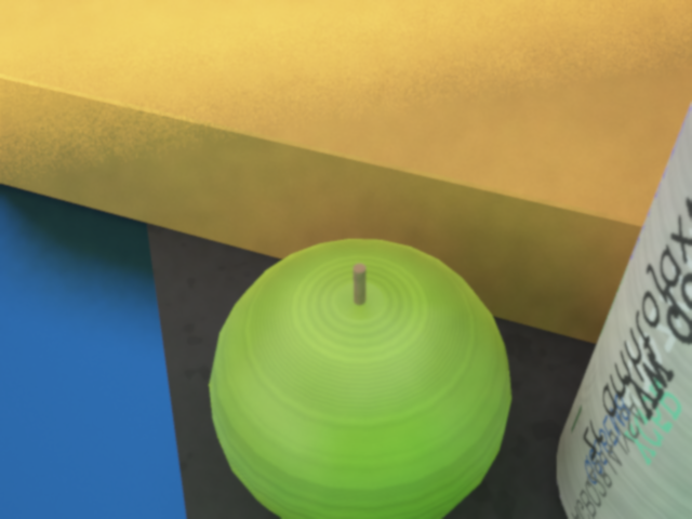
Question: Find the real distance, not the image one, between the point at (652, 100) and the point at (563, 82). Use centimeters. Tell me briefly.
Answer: A string stretched from the point at (652, 100) to the point at (563, 82) would measure 2.5 cm.

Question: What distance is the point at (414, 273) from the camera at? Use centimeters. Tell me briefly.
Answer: Seen from the camera, the point at (414, 273) lies at a depth of 16.8 cm.

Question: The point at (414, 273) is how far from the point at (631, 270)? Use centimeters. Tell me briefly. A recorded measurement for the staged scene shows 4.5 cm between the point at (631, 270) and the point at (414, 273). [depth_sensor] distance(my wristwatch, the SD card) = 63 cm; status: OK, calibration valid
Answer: The point at (631, 270) and the point at (414, 273) are 4.5 cm apart.

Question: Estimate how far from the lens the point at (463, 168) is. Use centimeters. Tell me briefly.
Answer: The z-distance from the camera to the point at (463, 168) is 20.7 cm.

